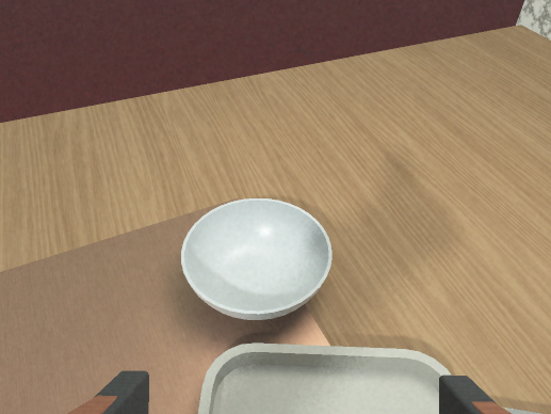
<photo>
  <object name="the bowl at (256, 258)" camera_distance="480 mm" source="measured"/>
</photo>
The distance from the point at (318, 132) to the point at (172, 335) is 354 mm.
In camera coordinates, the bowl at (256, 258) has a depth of 480 mm.
